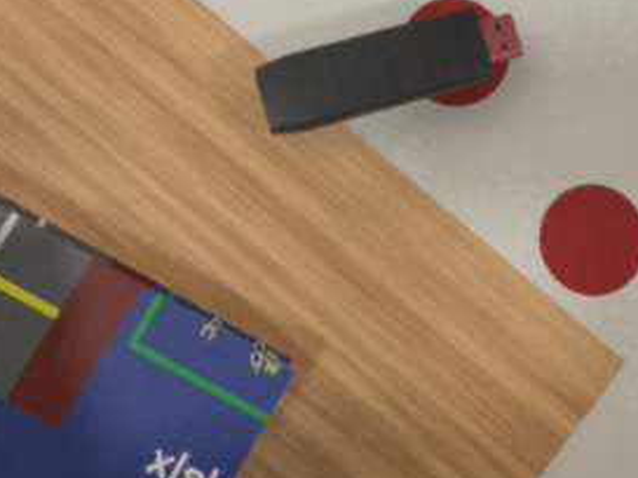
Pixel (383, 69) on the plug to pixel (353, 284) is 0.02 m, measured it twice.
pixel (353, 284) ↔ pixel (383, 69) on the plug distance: 0.02 m
